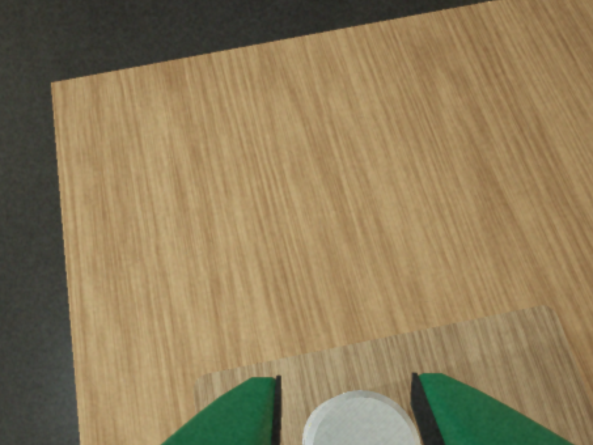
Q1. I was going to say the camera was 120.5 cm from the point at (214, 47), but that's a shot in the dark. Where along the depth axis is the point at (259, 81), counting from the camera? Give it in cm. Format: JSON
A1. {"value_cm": 50.6}

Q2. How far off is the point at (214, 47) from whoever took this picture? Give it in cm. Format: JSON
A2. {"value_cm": 139.4}

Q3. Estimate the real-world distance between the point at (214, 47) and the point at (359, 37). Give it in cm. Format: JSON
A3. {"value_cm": 96.5}

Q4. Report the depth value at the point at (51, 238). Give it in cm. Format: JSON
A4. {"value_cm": 117.6}

